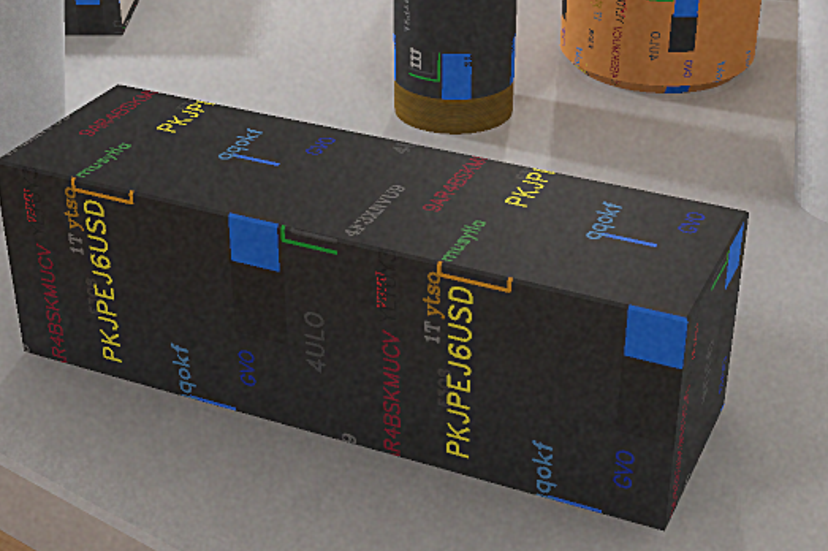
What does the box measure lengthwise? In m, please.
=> 0.211 metres
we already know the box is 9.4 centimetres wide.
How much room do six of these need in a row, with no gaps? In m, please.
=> 0.564 metres
